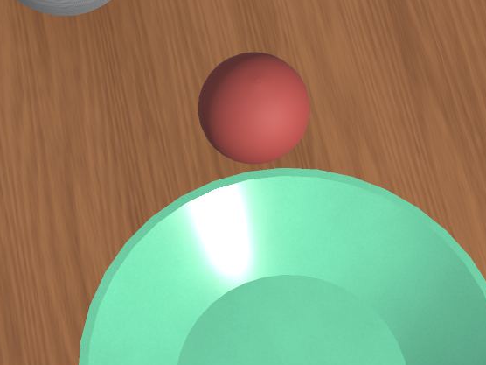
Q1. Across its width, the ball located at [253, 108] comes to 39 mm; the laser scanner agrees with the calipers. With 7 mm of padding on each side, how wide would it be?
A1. 53 mm

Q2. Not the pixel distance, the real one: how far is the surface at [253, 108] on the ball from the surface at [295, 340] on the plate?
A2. 81 mm

